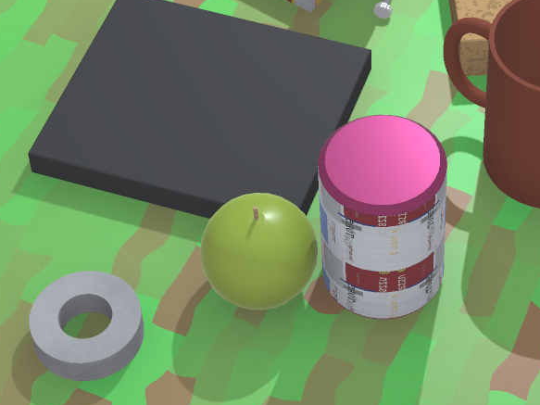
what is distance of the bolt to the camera About 1.343 metres
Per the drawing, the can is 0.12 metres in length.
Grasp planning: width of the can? About 0.069 metres
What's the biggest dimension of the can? 0.12 metres
